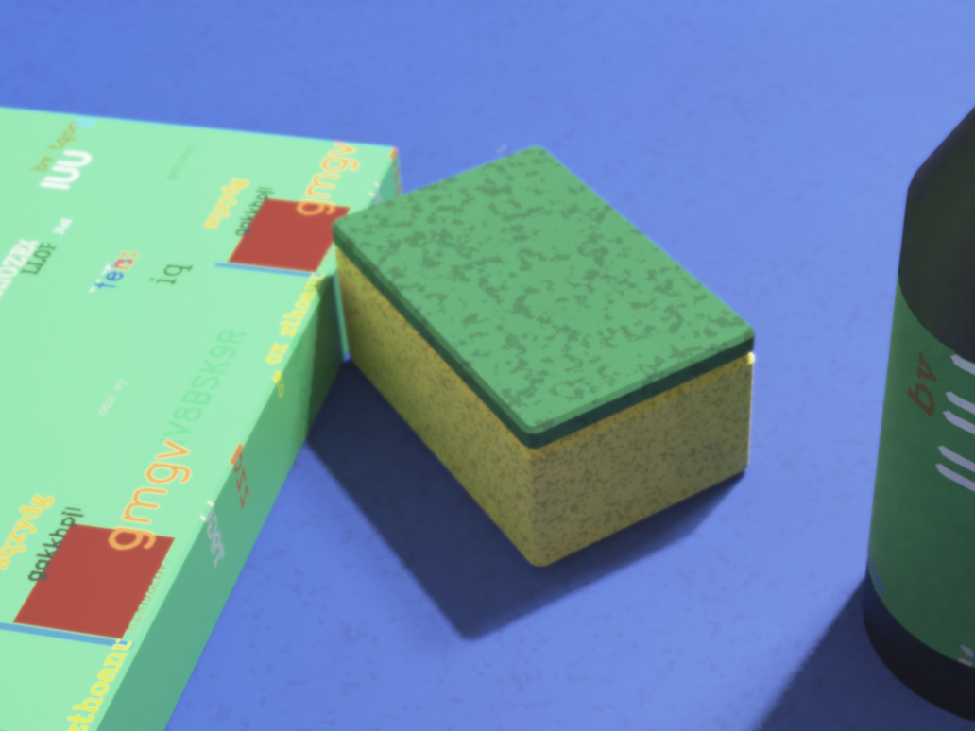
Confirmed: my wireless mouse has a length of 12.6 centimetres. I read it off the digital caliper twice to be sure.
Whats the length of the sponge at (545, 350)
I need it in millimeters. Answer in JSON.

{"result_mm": 94}

